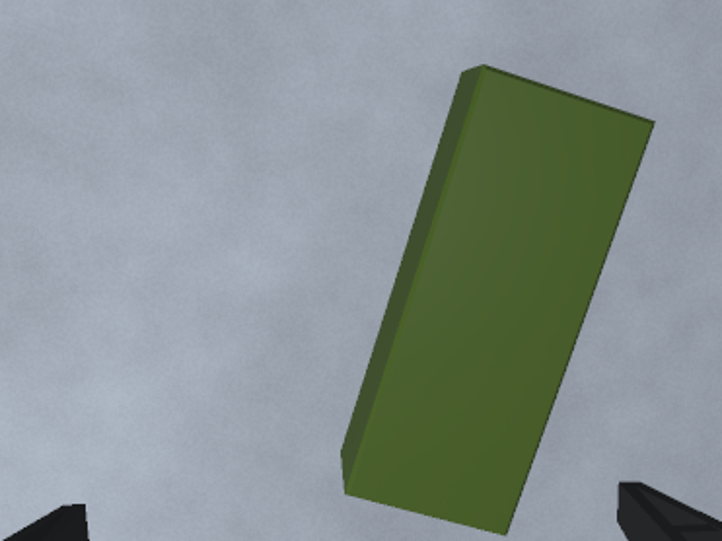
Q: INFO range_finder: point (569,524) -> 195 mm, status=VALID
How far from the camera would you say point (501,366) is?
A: 162 mm
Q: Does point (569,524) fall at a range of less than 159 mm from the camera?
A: no
